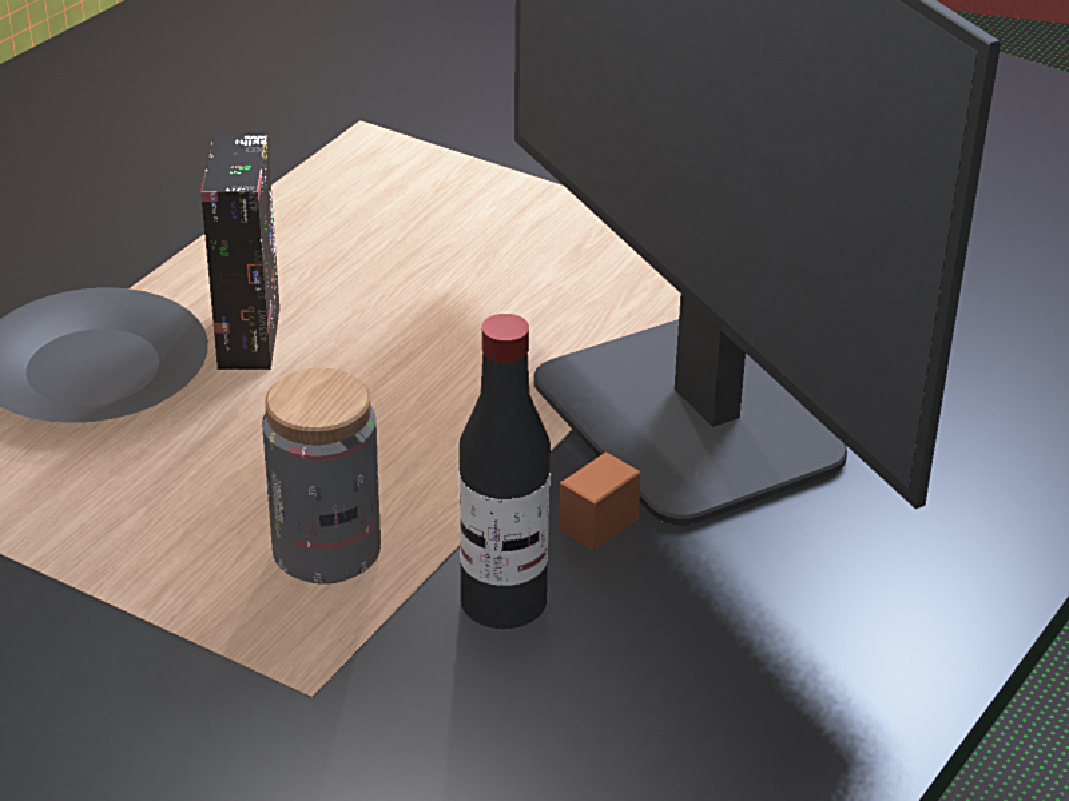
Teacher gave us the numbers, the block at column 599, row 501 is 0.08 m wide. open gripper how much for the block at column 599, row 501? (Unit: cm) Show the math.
Actual span = 8.0 cm (your figure)
There's nothing to calculate: the width is 8.0 cm.
